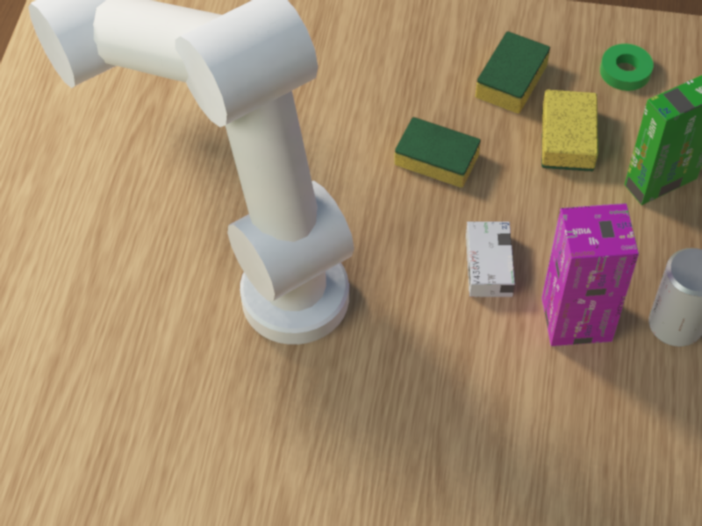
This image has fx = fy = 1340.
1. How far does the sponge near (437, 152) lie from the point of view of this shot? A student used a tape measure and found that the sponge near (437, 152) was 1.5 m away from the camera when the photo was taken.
1.5 m
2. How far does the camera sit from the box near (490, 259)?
around 1.42 m
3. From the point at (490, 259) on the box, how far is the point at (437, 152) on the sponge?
around 0.15 m
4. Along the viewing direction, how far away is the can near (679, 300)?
around 1.32 m
